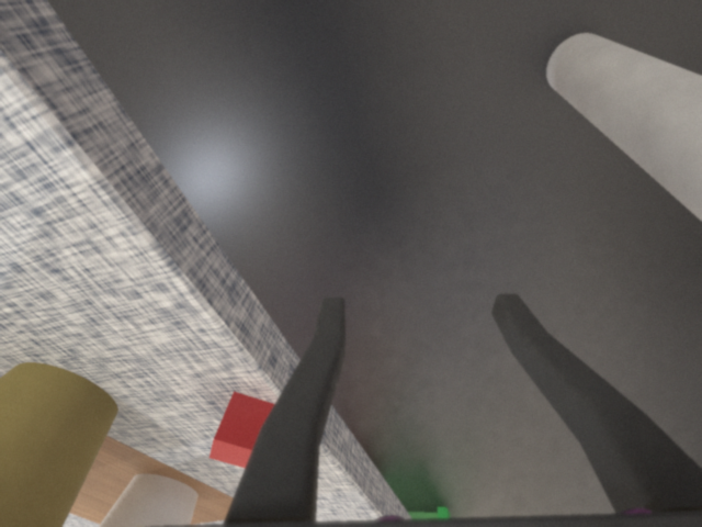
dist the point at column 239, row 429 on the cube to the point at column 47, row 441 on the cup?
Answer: Around 92 mm, point to point.
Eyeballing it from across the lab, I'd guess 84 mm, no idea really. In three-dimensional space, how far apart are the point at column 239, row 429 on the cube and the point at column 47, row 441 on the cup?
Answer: It's about 92 mm.
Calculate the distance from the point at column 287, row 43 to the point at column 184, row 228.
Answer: About 633 mm, straight-line.
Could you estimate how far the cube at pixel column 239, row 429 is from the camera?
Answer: It's about 175 mm away.
